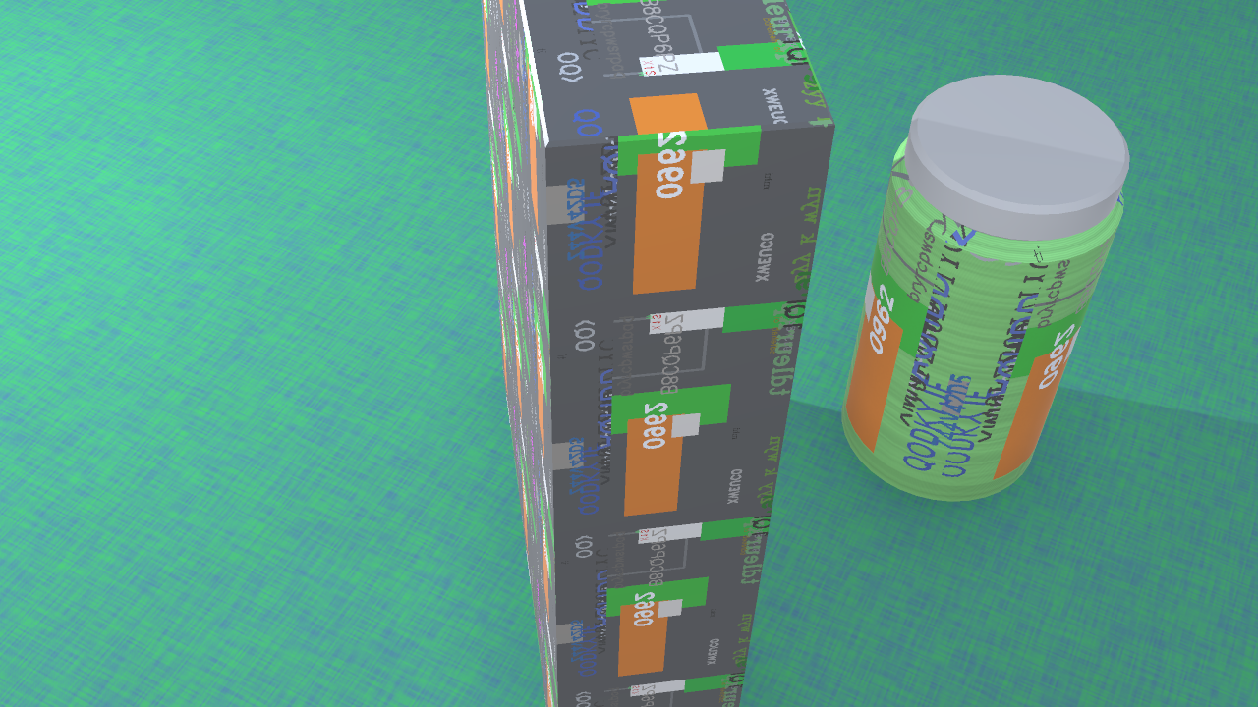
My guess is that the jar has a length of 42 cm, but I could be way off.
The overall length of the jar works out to 16.1 cm.
